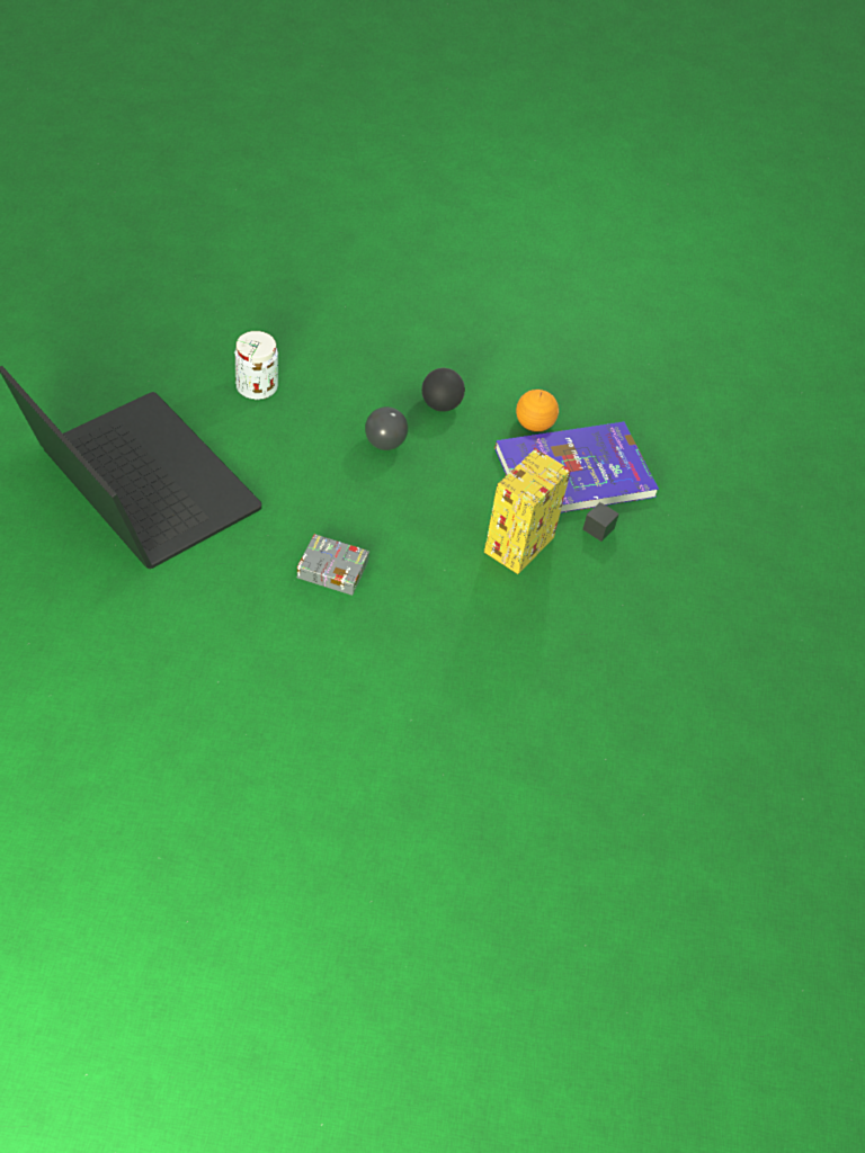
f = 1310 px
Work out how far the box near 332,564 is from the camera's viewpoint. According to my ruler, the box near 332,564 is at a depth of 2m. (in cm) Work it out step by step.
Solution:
Depth ≈ 200.0 cm (as stated)
So the depth is 200.0 cm.
